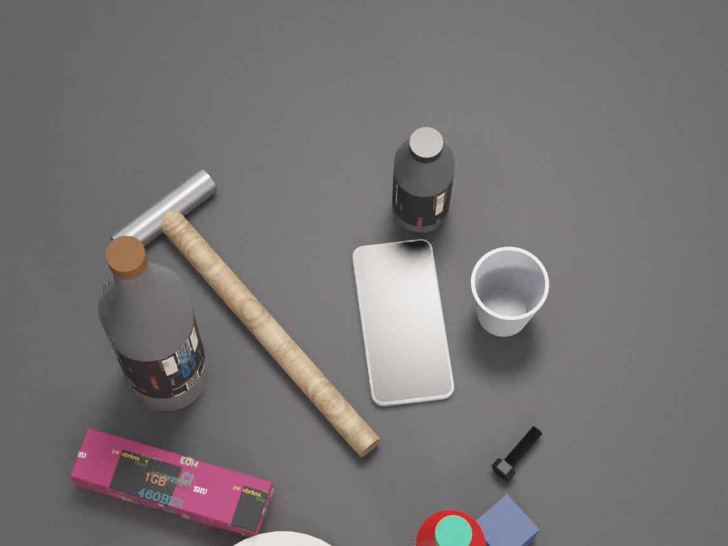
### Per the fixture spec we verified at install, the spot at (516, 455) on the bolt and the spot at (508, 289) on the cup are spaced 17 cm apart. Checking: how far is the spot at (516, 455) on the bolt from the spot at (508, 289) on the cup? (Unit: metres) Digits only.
0.17

